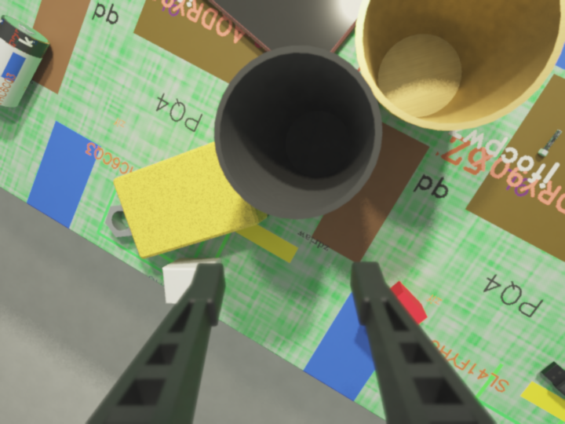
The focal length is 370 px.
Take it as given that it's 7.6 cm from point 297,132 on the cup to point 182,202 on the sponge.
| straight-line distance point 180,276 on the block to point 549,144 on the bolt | 21 cm |
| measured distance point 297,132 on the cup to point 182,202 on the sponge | 7.6 cm |
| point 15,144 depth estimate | 24.9 cm |
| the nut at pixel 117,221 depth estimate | 23.7 cm |
